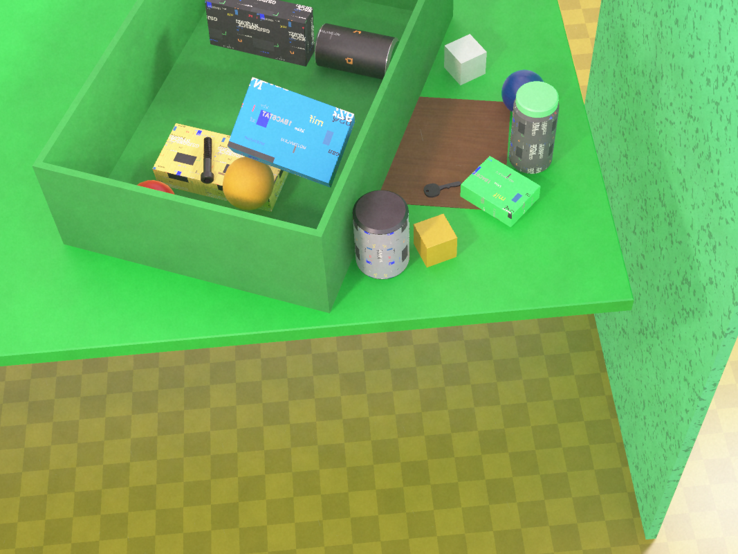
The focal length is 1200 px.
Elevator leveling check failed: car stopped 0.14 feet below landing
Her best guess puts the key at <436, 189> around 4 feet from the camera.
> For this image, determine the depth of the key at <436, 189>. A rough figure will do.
Around 6 feet
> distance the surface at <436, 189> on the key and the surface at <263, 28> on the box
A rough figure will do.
Around 1 foot
